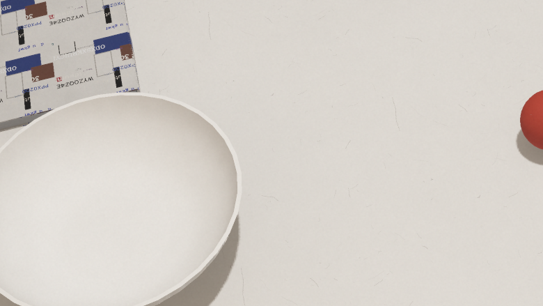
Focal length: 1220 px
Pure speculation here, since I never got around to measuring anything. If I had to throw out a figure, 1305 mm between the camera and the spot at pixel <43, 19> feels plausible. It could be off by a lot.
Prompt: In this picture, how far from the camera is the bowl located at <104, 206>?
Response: The bowl located at <104, 206> sits about 876 mm away.

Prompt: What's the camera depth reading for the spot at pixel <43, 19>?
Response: The depth is 1001 mm.

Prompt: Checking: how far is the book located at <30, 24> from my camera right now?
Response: Estimated at 999 mm.

